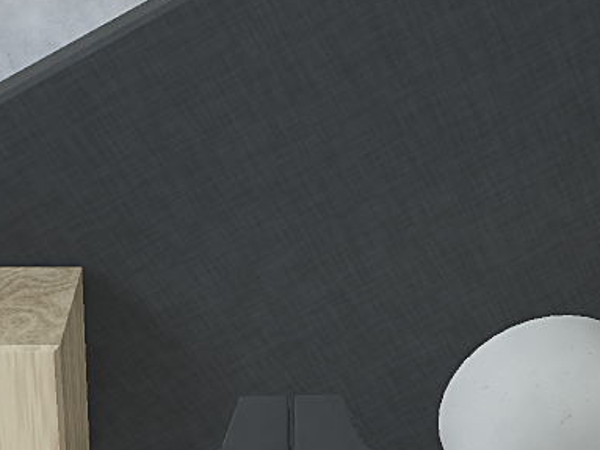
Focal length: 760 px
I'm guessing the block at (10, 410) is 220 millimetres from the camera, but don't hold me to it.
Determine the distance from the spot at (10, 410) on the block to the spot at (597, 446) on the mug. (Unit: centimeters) The 3D distance between the spot at (10, 410) on the block and the spot at (597, 446) on the mug comes to 16.3 centimeters.
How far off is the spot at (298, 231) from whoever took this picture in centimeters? The z-distance from the camera to the spot at (298, 231) is 24.7 centimeters.
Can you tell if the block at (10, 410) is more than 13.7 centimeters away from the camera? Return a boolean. true
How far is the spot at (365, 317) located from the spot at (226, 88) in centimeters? As the crow flies, the spot at (365, 317) to the spot at (226, 88) is 9.4 centimeters.
